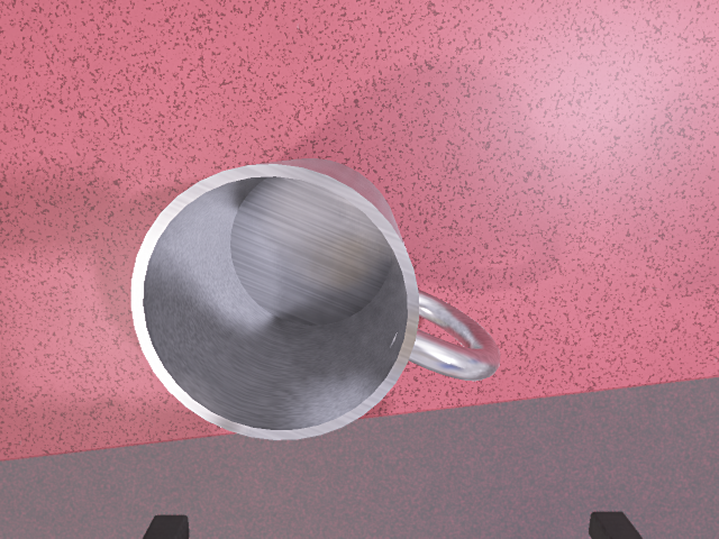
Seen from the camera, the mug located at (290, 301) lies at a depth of 219 mm.
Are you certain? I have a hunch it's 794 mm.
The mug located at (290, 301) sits 219 mm from the camera.
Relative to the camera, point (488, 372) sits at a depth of 152 mm.
